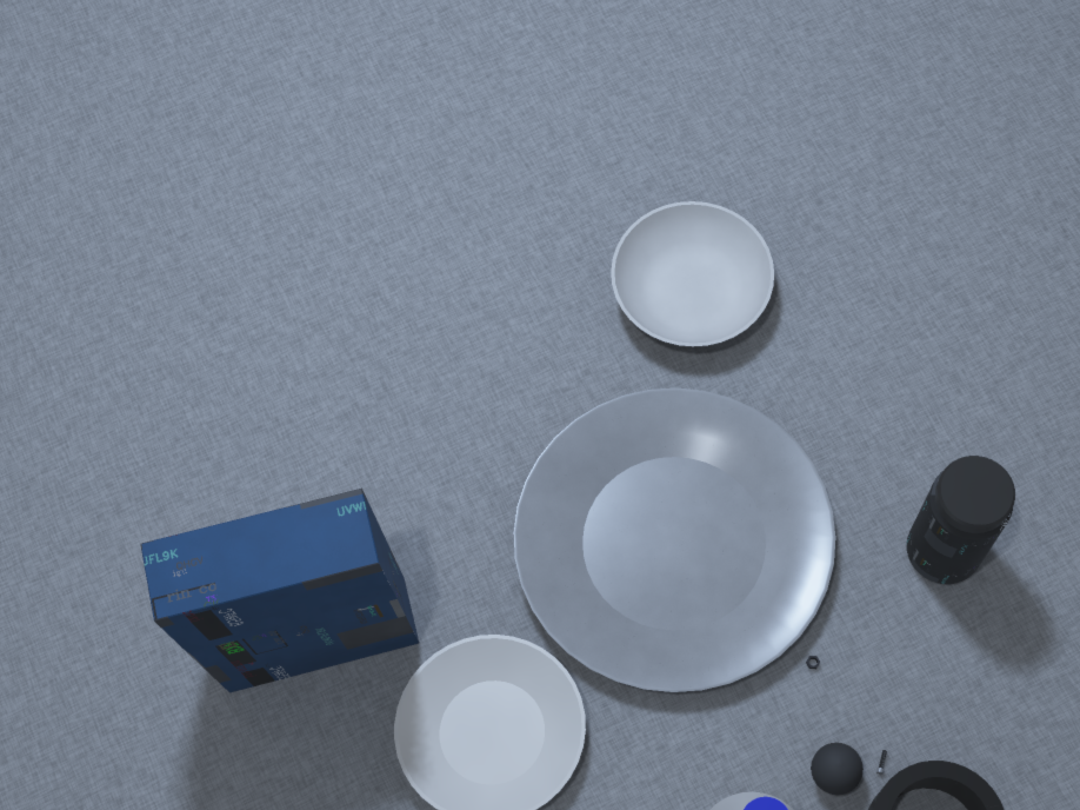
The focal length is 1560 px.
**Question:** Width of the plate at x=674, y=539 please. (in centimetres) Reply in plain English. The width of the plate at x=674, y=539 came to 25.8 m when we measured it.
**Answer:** I think there's been a mix-up: it looks like 25.8 centimetres, not 25.8 m.

